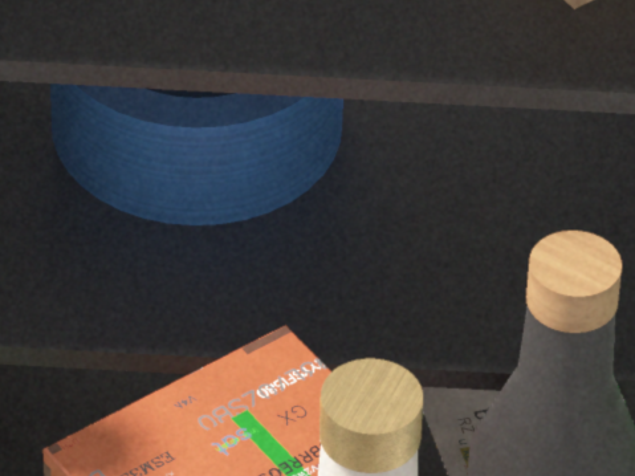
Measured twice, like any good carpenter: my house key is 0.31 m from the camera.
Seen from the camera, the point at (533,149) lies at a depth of 1.53 m.
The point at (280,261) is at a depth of 1.49 m.
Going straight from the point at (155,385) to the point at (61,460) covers 0.26 m.
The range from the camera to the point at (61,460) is 1.37 m.
